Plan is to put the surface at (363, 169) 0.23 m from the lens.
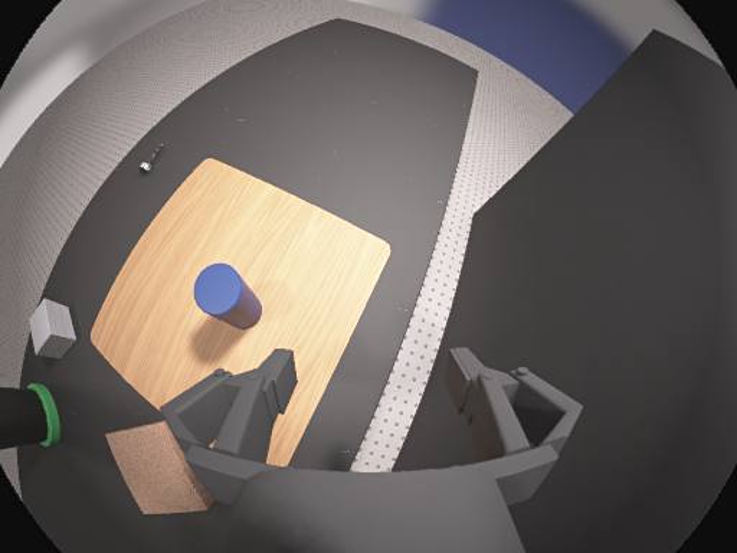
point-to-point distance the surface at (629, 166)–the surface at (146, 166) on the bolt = 0.878 m
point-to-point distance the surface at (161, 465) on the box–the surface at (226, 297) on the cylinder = 0.196 m
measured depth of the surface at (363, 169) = 0.324 m
